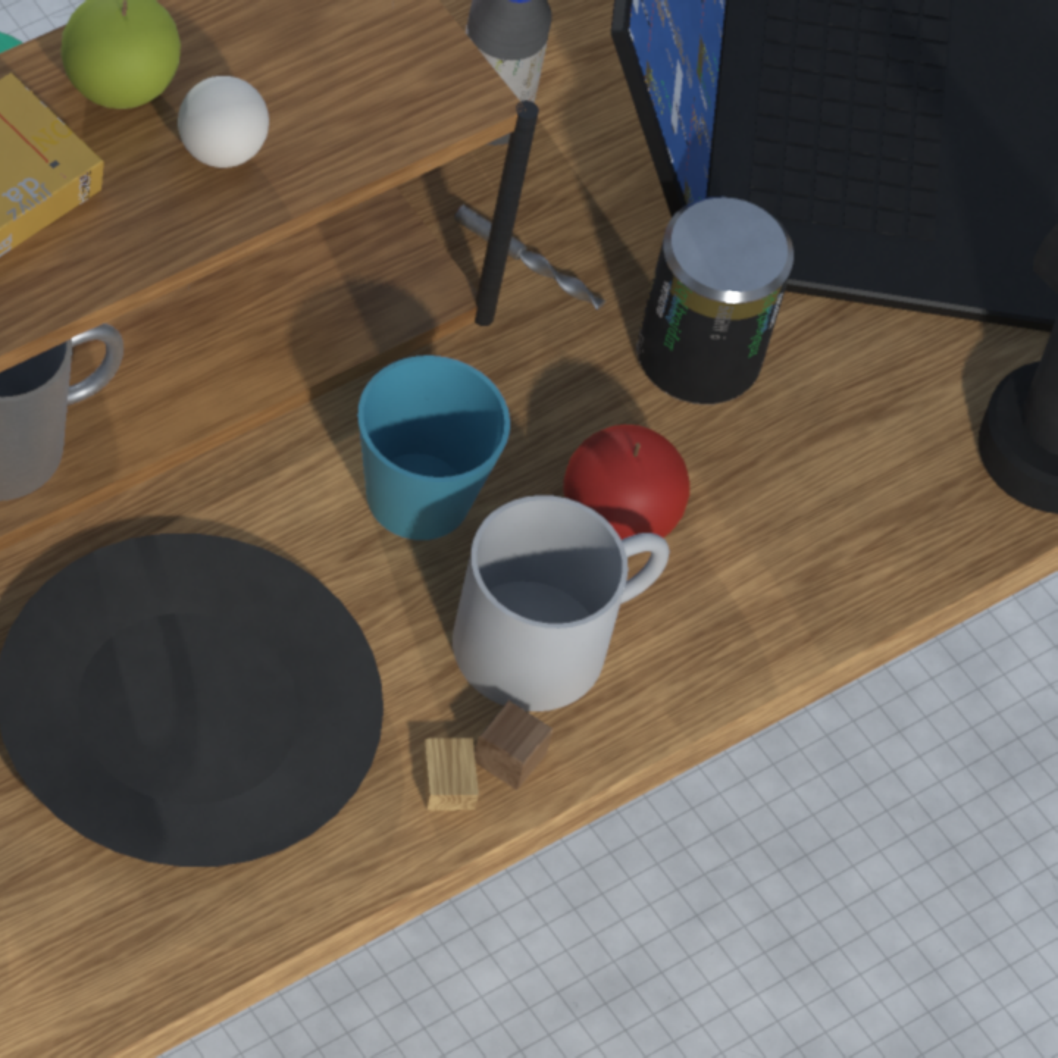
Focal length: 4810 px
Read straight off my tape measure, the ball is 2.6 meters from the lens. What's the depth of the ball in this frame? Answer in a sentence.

The z-distance from the camera to the ball is 2.6 meters.

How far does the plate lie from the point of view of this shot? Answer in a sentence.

The range from the camera to the plate is 2.68 meters.

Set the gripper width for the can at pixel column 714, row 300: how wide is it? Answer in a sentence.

The width across the can at pixel column 714, row 300 works out to 0.07 meters.

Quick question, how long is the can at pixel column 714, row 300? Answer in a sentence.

The true length of the can at pixel column 714, row 300, not its pixel size, is 0.13 meters.

